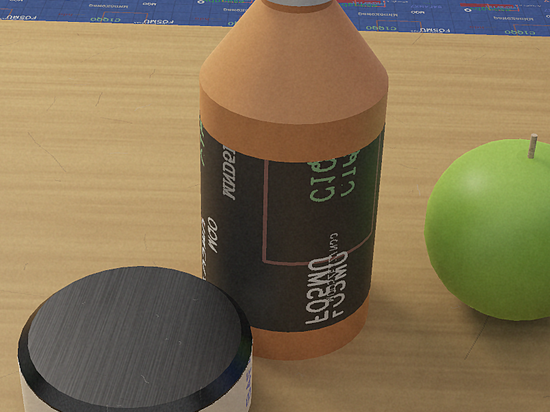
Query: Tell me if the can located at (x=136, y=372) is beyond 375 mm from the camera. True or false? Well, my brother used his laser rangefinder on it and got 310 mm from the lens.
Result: false
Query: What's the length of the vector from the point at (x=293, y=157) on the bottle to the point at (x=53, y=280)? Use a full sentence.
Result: As the crow flies, the point at (x=293, y=157) on the bottle to the point at (x=53, y=280) is 115 mm.
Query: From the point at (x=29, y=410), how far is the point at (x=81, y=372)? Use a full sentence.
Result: A straight line from the point at (x=29, y=410) to the point at (x=81, y=372) would be 21 mm long.
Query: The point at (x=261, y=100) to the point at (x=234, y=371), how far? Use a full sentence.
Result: As the crow flies, the point at (x=261, y=100) to the point at (x=234, y=371) is 75 mm.
